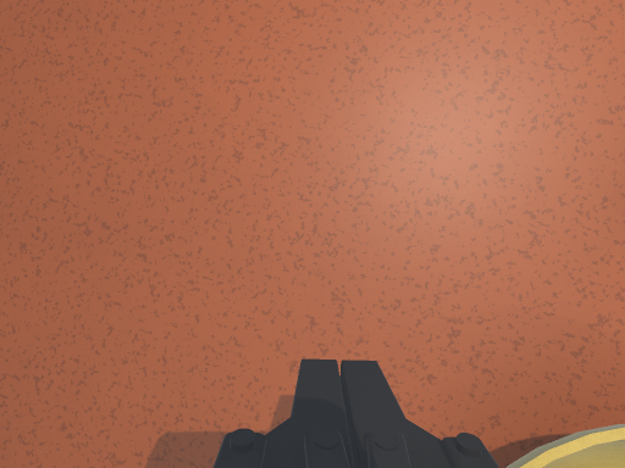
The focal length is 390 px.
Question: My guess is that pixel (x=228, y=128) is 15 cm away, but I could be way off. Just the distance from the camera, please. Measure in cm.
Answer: approximately 17.7 cm

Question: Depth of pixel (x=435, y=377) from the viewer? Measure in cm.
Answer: approximately 15.6 cm

